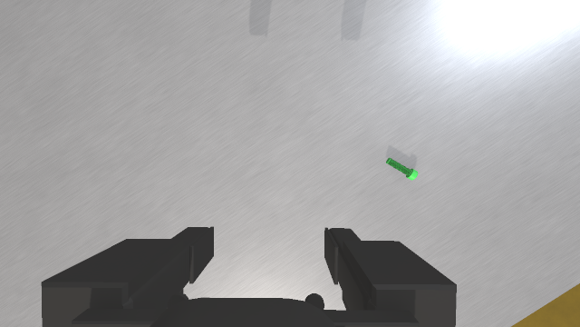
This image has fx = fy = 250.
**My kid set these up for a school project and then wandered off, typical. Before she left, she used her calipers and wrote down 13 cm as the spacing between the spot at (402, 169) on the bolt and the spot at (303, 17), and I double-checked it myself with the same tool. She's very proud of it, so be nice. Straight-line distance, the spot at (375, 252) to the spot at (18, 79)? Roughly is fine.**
27 cm

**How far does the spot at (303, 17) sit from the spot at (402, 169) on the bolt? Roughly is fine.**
13 cm

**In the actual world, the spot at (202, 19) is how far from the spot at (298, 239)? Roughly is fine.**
18 cm

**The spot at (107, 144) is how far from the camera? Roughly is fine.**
18 cm

